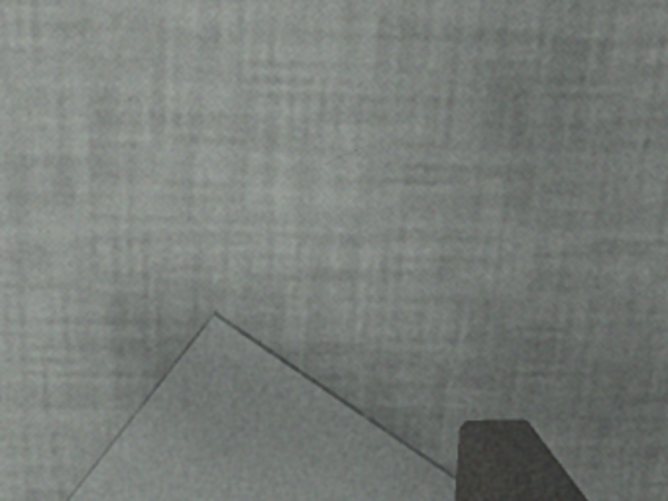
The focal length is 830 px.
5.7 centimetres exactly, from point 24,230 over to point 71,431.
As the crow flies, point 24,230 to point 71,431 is 5.7 centimetres.
